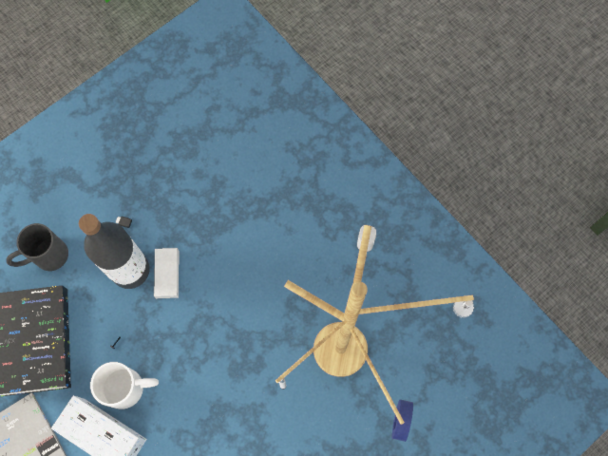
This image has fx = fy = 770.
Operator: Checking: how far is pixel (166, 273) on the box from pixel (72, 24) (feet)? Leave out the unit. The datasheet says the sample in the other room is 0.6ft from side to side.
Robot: 4.6
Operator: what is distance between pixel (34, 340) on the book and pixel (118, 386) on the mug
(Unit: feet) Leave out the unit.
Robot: 0.6
